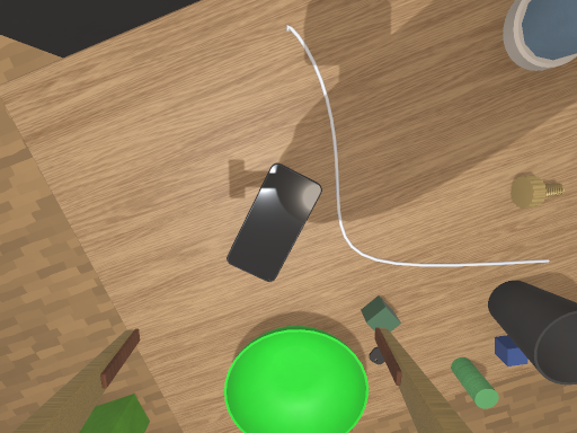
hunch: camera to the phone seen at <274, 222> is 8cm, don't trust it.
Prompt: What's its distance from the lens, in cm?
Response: 39.8 centimetres.

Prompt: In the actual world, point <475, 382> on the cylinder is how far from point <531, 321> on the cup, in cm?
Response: 11.8 centimetres.

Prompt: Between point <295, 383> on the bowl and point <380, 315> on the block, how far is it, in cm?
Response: 16.6 centimetres.

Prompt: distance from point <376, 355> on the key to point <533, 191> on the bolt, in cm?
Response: 28.6 centimetres.

